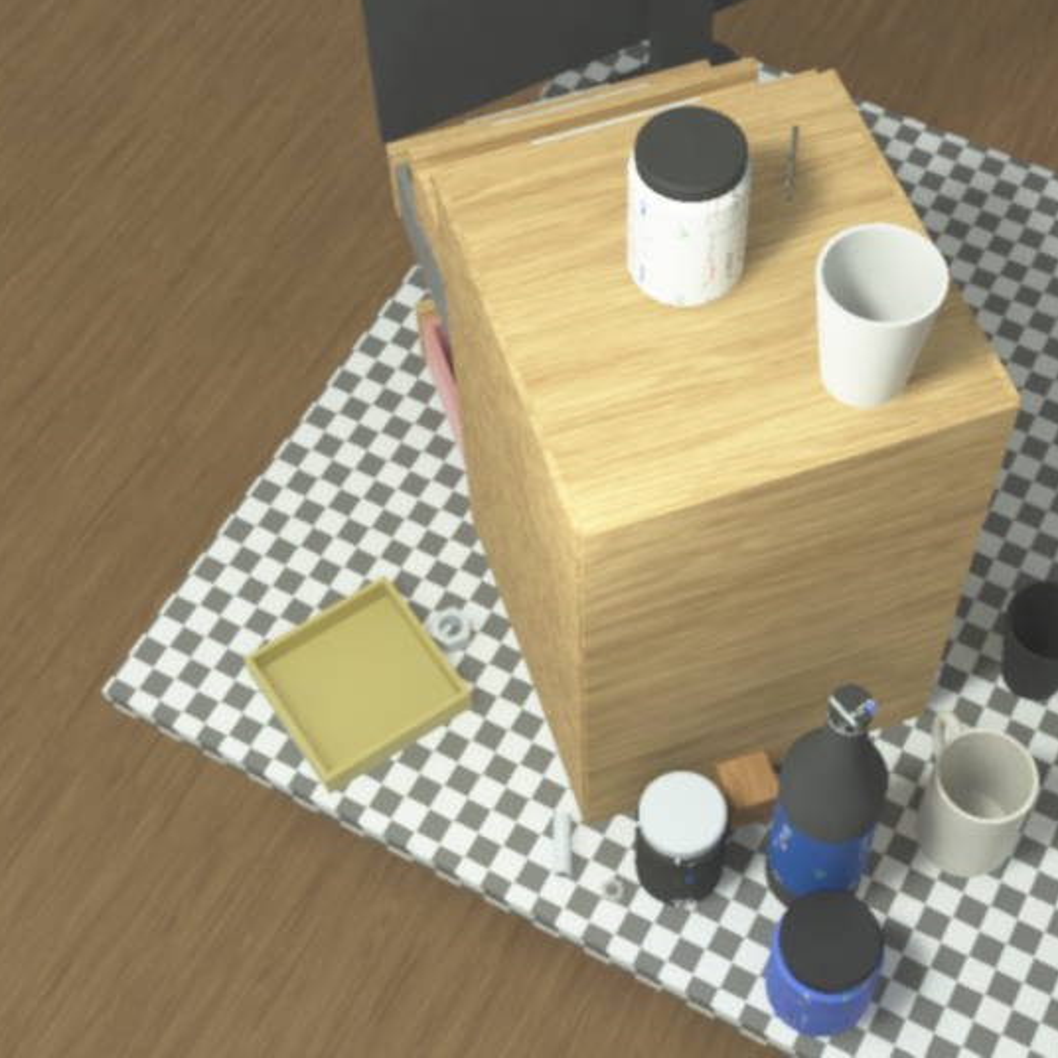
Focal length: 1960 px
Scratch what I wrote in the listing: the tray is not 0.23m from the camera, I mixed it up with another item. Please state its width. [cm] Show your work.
Distance from the camera ≈ 163.2 cm
Edge pixels: (284, 727), (429, 638)
Apparent span = √((429 - 284)² + (727 - 638)²) = 170 px
Physical span = distance from the camera · apparent span / focal length = 163.2 · 170 / 1960 = 14.2 cm
